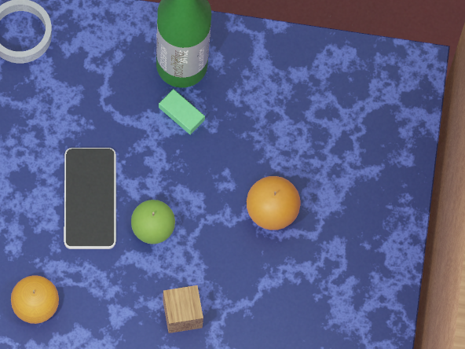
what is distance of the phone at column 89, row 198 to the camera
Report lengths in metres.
3.45 m.
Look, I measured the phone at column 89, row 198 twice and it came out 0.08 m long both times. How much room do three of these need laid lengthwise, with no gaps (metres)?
0.24 m.
